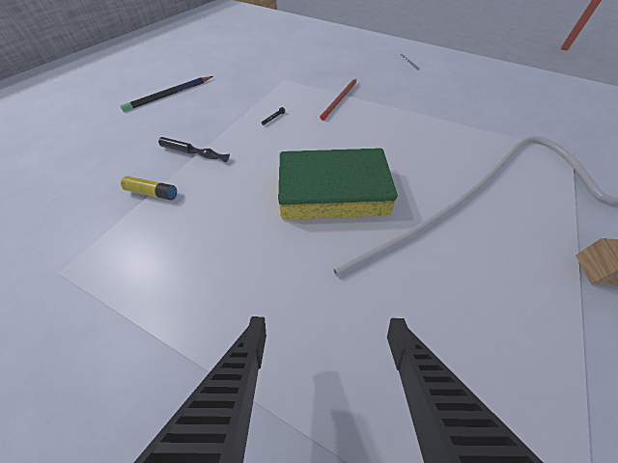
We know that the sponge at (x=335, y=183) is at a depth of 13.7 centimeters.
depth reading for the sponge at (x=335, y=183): 13.7 centimeters
